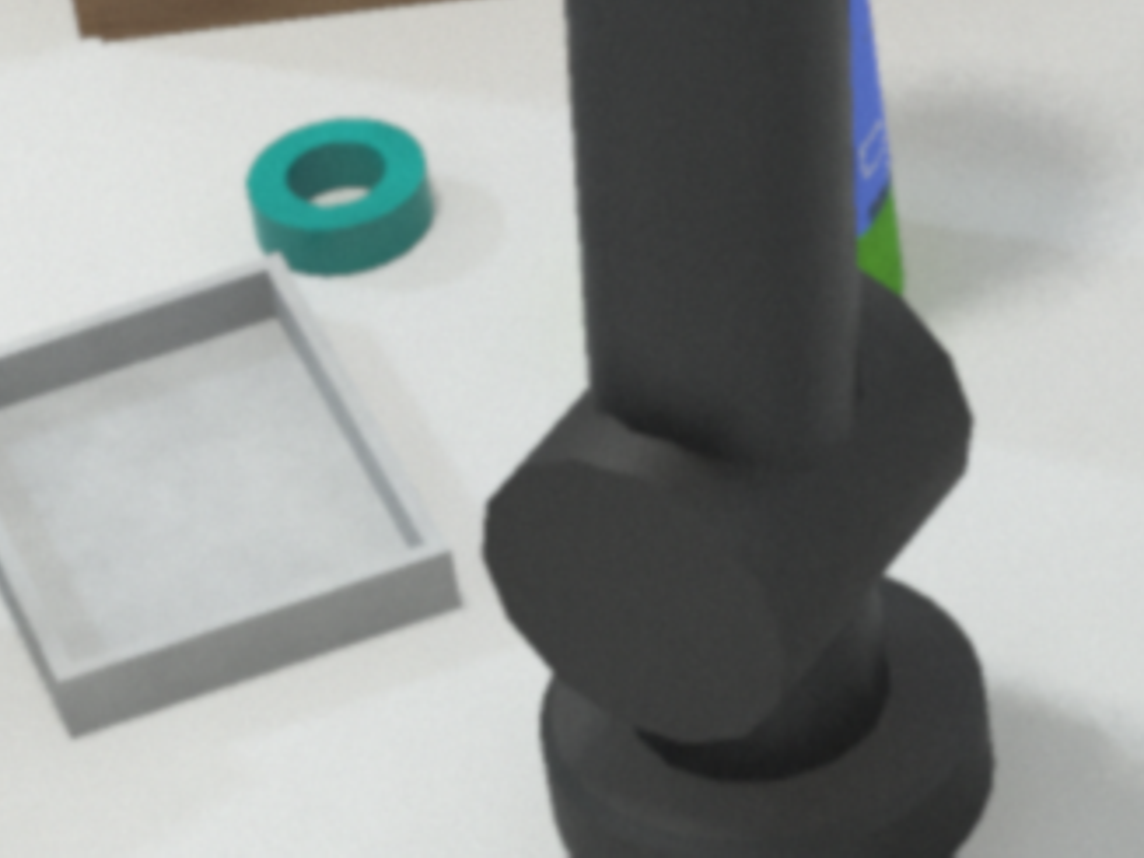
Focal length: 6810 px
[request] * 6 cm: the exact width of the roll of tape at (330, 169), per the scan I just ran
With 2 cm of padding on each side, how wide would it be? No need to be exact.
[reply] 10 cm
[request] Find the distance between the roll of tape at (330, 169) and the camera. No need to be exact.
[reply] 228 cm
